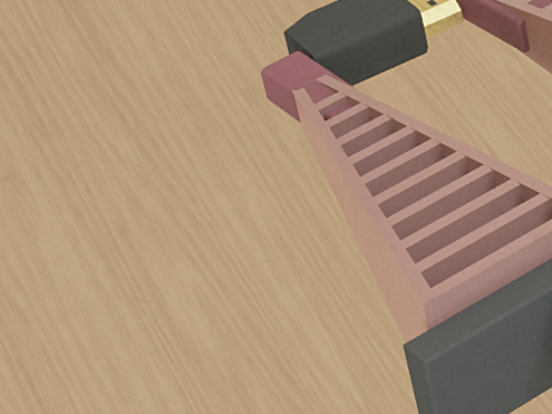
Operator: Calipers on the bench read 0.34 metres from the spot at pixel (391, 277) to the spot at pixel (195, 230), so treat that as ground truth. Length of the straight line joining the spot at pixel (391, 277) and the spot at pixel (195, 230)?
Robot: 0.34 metres
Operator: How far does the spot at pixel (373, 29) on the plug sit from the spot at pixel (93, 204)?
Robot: 0.312 metres
